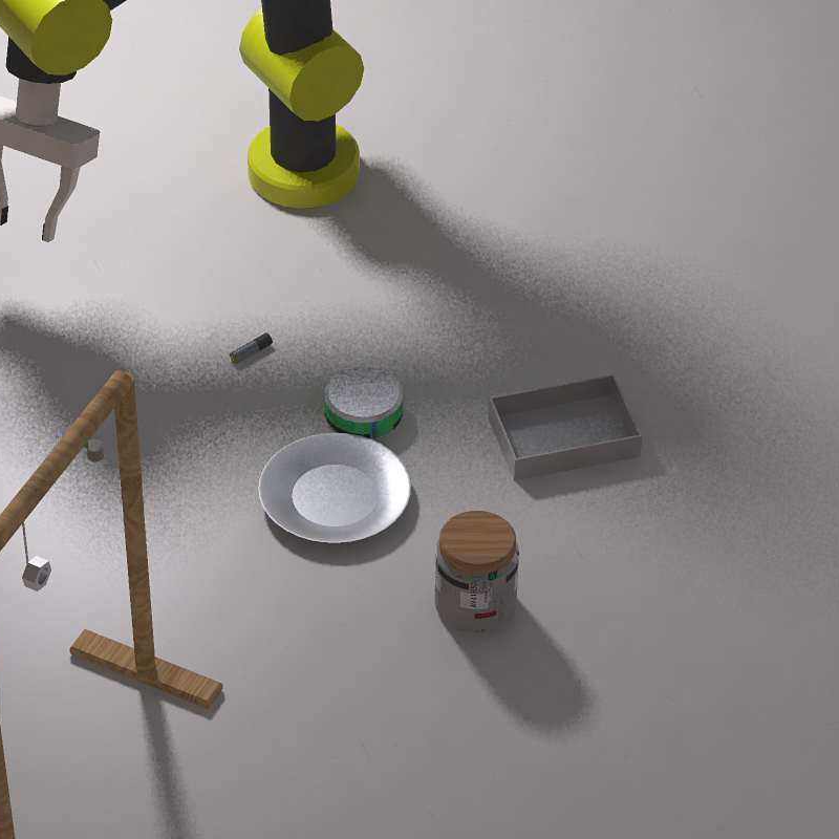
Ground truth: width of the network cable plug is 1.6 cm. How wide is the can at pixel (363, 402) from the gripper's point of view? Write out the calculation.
Distance from the camera ≈ 341.7 cm
Endpoints: (324, 403), (402, 403)
Size in pixels = 402 - 324 = 78 px
Focal length ≈ 3180 px
Physical size = distance from the camera × size in pixels / focal length = 341.7 × 78 / 3180 = 8.4 cm
